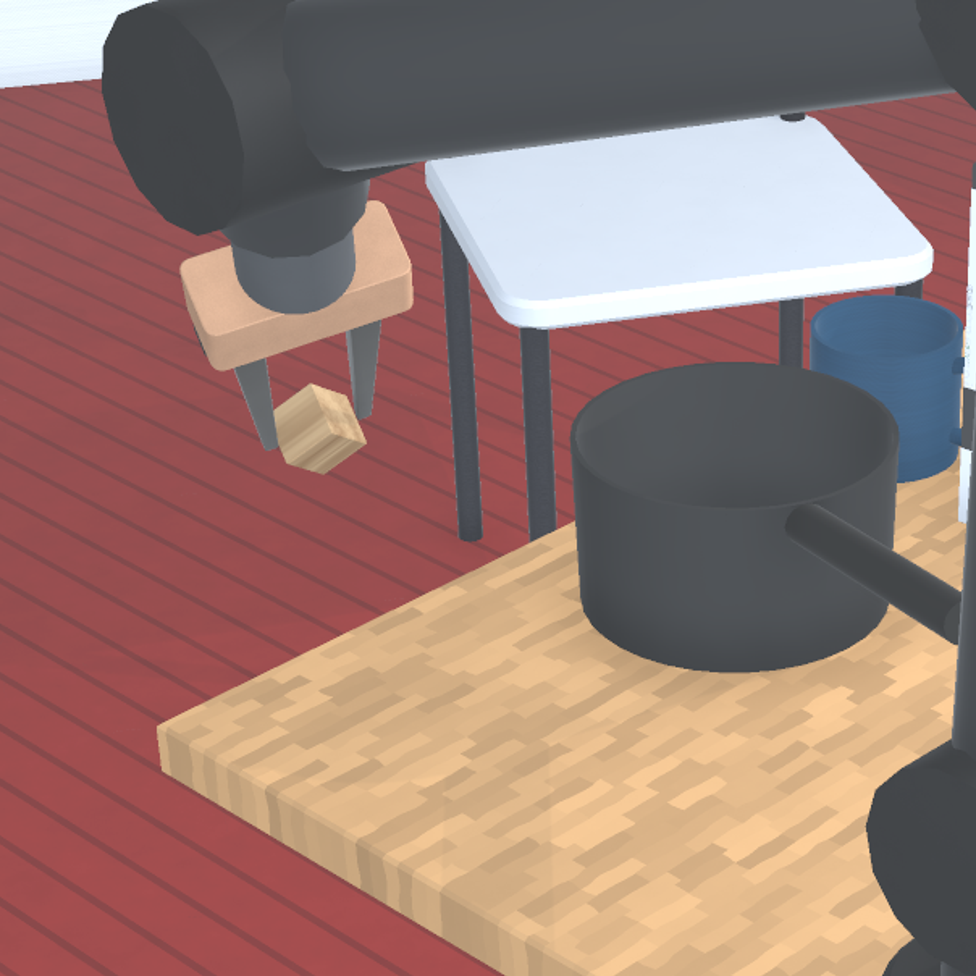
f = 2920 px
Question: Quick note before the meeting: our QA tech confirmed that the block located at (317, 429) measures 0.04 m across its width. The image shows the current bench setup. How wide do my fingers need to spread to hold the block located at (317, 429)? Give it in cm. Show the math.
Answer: Actual size ≈ 4.0 cm (as stated)
Answer: 4.0 cm
